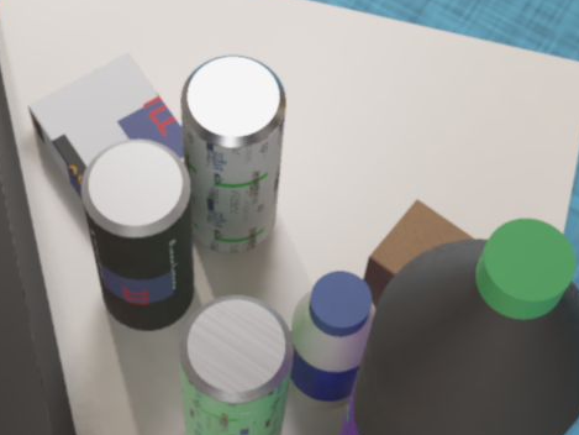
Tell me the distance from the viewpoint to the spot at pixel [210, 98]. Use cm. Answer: 67.5 centimetres
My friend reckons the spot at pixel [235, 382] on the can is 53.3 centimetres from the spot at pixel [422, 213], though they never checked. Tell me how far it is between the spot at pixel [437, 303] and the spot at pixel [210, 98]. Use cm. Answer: 22.9 centimetres
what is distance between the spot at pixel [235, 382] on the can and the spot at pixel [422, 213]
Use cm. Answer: 17.2 centimetres
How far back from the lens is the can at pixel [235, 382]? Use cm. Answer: 61.1 centimetres
